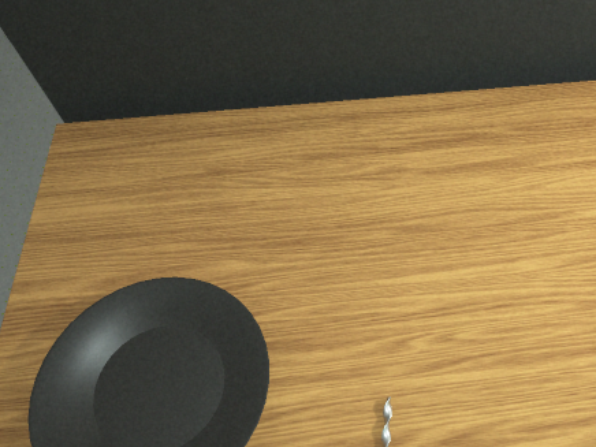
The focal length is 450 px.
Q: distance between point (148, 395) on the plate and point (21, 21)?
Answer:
About 470 mm
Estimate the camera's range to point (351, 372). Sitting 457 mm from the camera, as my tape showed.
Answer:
457 mm
